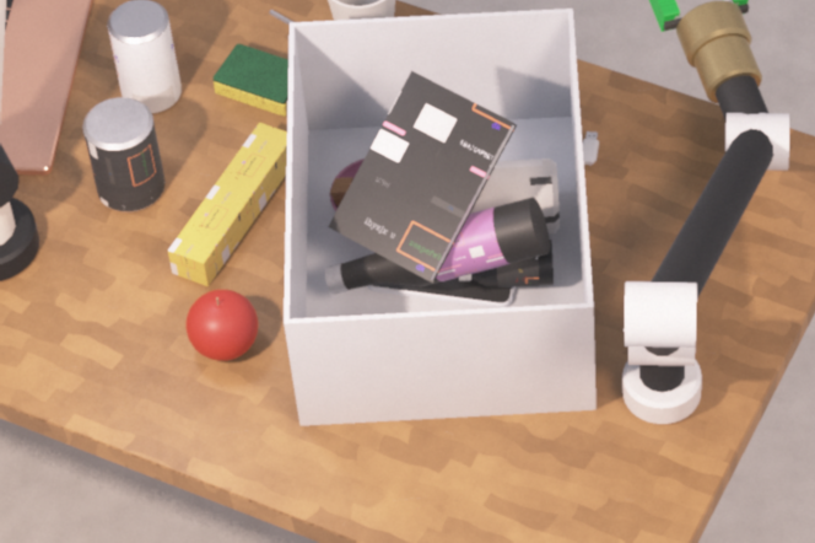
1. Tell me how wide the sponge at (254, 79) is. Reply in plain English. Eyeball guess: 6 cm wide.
8 cm or so.
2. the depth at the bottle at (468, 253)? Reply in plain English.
Depth: 294 cm.
